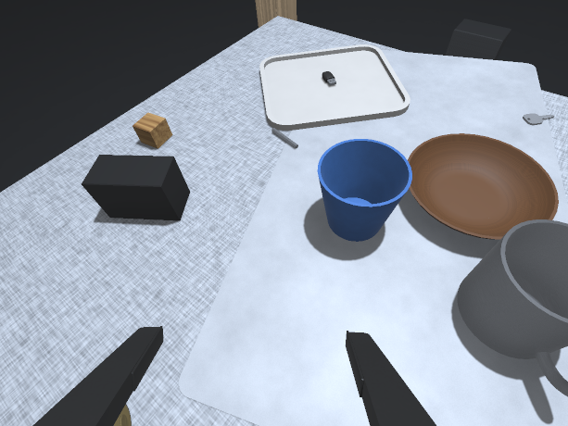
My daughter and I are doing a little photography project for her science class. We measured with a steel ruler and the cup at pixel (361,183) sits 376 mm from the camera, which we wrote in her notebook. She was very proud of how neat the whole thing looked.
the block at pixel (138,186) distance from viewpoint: 345 mm
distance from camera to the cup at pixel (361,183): 376 mm
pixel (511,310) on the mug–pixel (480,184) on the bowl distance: 197 mm
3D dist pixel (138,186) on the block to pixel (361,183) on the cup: 250 mm
